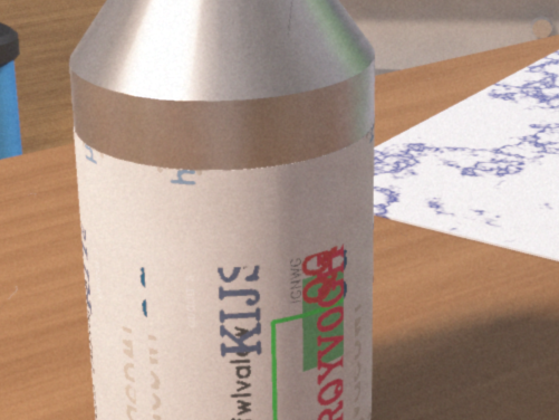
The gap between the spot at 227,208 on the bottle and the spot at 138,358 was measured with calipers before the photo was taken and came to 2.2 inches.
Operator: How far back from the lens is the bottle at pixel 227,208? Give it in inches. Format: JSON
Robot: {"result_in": 15.3}
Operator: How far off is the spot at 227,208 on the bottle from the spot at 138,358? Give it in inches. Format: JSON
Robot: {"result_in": 2.2}
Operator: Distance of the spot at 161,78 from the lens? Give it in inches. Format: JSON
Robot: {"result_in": 15.1}
